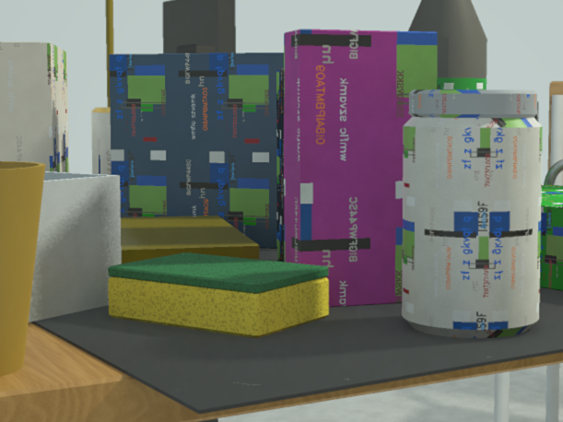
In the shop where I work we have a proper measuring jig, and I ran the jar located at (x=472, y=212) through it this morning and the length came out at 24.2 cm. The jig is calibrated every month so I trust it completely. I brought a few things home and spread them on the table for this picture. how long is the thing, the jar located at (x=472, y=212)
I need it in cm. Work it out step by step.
Physical span ≈ 24.2 cm (from the question)
Answer: 24.2 cm
